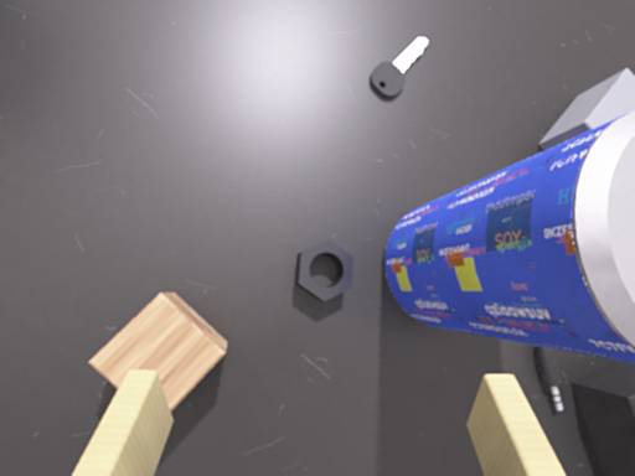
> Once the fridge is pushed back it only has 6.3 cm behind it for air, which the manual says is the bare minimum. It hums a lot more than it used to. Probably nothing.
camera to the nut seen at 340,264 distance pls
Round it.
Approx. 18 cm
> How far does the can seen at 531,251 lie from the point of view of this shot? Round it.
Approx. 10 cm
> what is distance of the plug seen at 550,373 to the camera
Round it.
Approx. 20 cm
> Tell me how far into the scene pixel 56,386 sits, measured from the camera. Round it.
Approx. 16 cm
